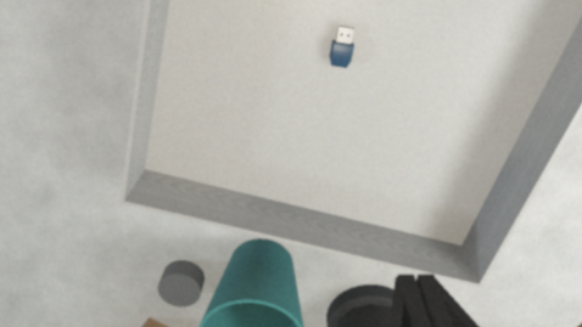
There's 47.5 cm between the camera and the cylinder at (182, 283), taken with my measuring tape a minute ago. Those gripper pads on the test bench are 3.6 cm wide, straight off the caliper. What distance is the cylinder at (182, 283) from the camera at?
The camera sees the cylinder at (182, 283) at a depth of 47.5 cm.

